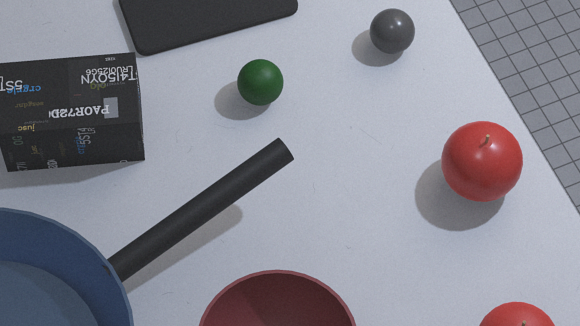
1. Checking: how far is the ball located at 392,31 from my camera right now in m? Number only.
1.32
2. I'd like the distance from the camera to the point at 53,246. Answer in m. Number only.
1.22
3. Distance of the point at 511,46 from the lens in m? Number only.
2.34
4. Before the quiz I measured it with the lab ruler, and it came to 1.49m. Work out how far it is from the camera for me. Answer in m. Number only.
1.49
